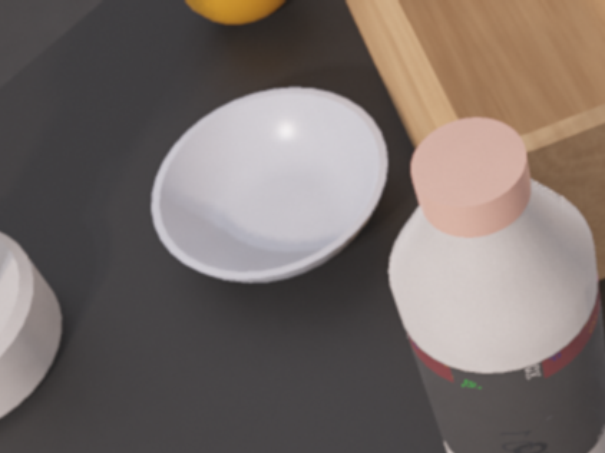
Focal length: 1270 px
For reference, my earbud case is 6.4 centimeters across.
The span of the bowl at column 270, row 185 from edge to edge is 9.5 centimeters.
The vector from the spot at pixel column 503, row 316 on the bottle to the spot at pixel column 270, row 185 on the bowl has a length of 20.6 centimeters.
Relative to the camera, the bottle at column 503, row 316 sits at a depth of 34.6 centimeters.
